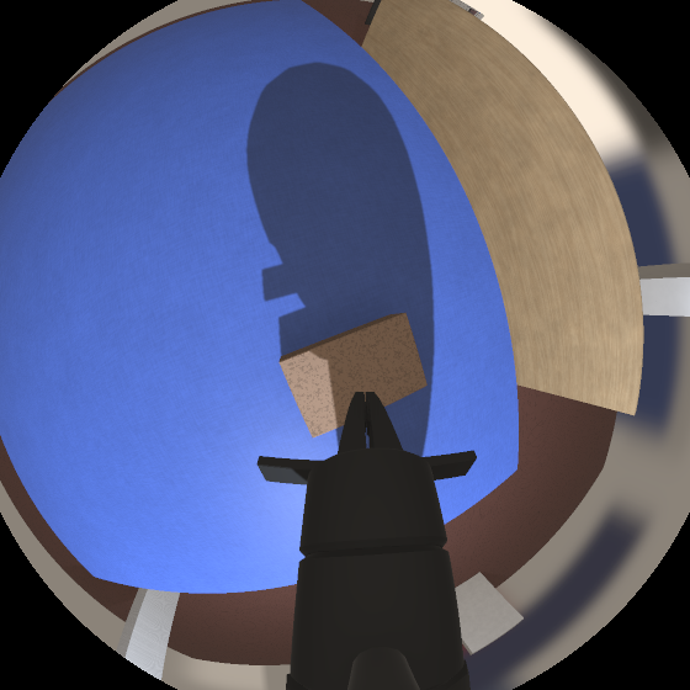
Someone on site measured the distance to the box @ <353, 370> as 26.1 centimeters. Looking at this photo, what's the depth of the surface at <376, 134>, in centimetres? That's 29.5cm.
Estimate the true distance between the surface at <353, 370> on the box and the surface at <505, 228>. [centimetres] It comes to 77cm.
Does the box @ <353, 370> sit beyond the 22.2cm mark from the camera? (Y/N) Y
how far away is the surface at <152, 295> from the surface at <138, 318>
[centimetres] 3.9cm
